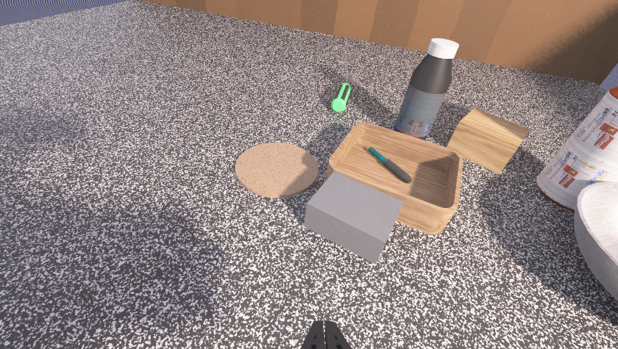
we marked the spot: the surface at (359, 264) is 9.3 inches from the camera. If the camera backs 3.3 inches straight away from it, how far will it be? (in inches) 12.6
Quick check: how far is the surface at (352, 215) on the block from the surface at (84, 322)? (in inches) 7.9
